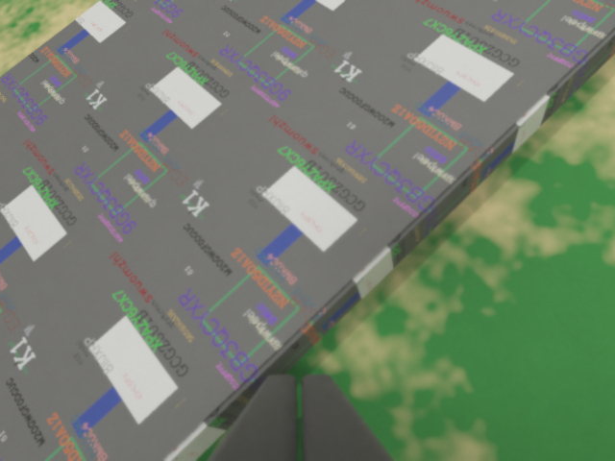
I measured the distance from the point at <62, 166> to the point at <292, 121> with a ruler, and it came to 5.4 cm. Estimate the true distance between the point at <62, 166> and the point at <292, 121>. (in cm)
5.4 cm
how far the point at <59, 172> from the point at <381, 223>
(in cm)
It comes to 7.4 cm.
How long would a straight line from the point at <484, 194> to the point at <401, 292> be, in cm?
It comes to 2.7 cm.
